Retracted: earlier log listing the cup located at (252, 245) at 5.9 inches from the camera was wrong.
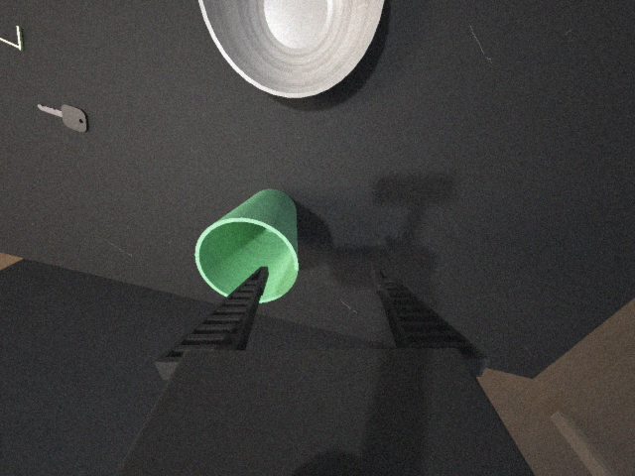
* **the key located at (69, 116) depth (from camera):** 9.8 inches.
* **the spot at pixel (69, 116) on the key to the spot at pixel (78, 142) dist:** 1 inch.
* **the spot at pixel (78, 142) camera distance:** 10.3 inches.
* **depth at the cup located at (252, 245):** 10.8 inches.
